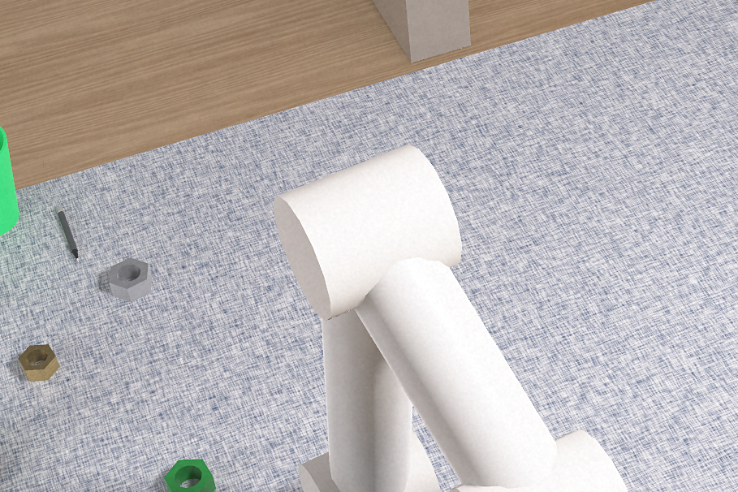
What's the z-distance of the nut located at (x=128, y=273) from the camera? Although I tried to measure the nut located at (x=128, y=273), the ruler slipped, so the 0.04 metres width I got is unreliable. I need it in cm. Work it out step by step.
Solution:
Physical size ≈ 4.2 cm
Edges: (110, 286), (150, 272)
Apparent size = sqrt((150 - 110)^2 + (286 - 272)^2) = 42 px
Focal length ≈ 1590 px
Depth = focal length * physical size / apparent size = 1590 * 4.2 / 42 = 159.0 cm
